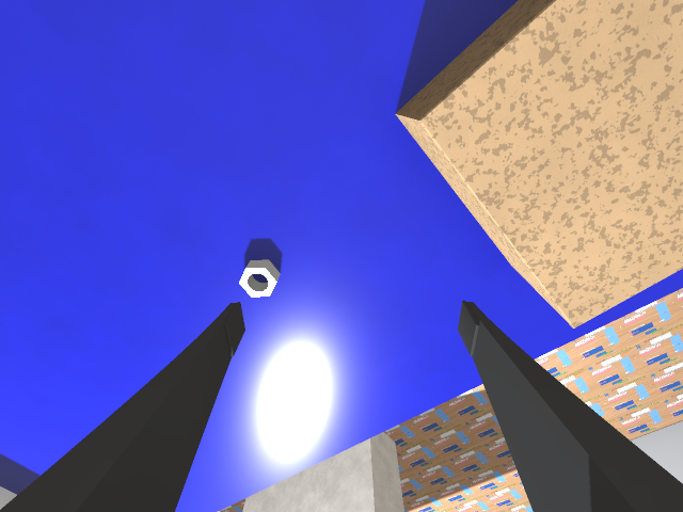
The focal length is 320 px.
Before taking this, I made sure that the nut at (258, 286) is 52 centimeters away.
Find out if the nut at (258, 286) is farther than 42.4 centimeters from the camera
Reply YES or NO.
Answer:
YES
